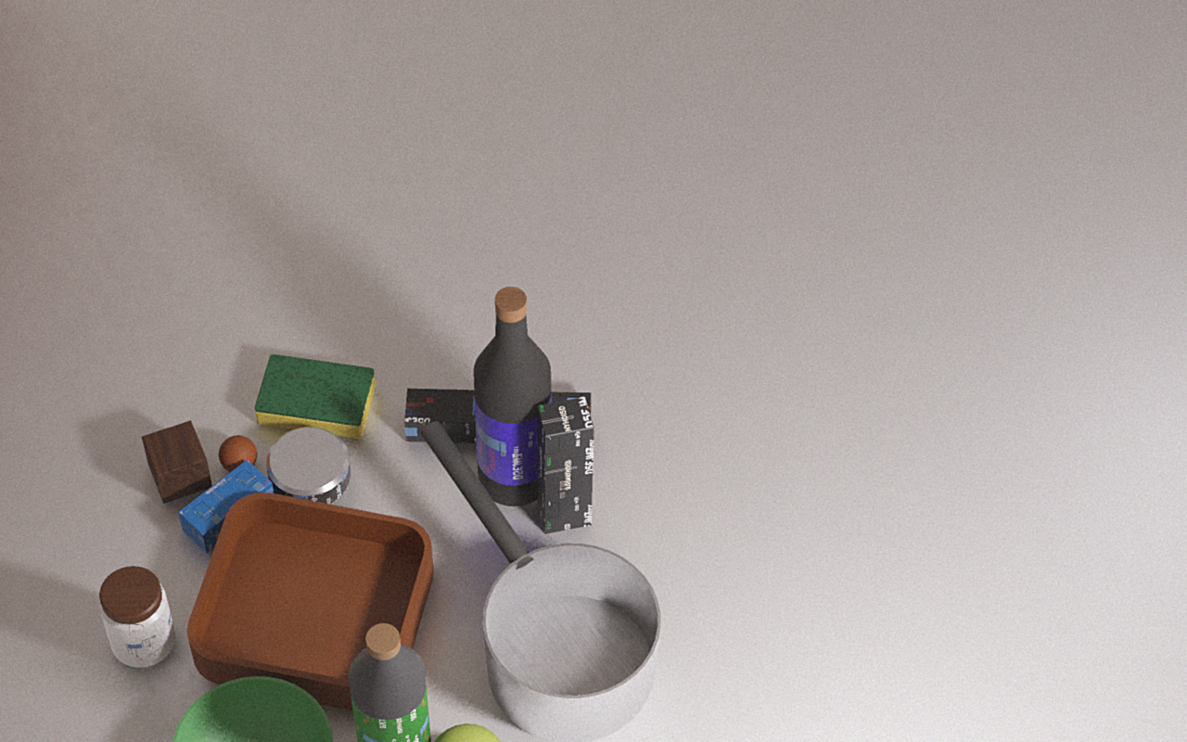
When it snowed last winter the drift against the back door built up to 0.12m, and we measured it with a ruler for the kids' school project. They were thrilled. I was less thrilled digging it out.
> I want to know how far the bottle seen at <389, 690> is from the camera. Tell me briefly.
2.14m, roughly.
